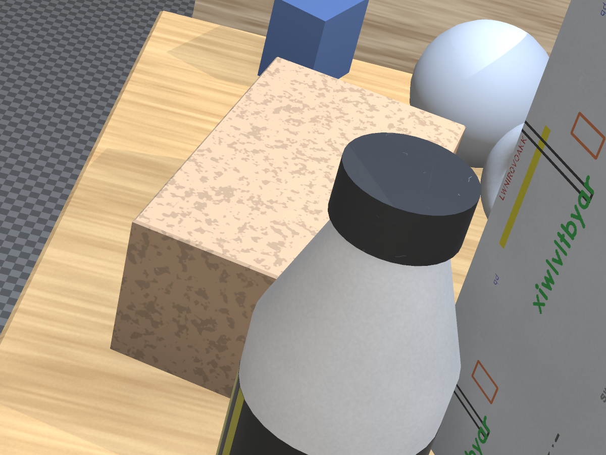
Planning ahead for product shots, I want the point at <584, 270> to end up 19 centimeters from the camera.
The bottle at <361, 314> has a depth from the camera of 25.9 centimeters.
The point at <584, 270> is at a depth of 33.7 centimeters.
